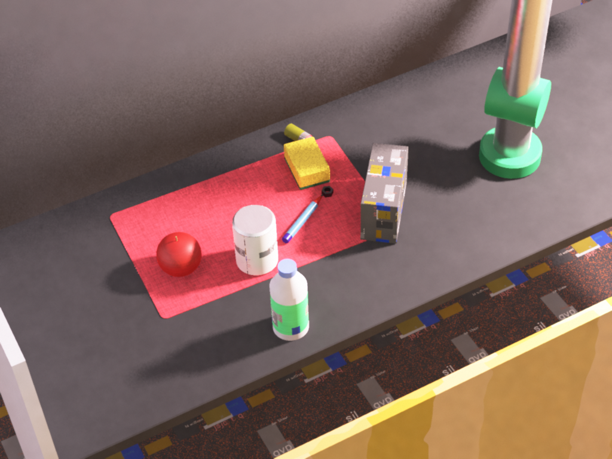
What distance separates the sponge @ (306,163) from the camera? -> 2.28 m.
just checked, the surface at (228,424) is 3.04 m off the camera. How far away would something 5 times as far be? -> 15.2 m.
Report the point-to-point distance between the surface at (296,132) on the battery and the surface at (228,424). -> 0.98 m.
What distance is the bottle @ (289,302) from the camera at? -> 1.98 m.
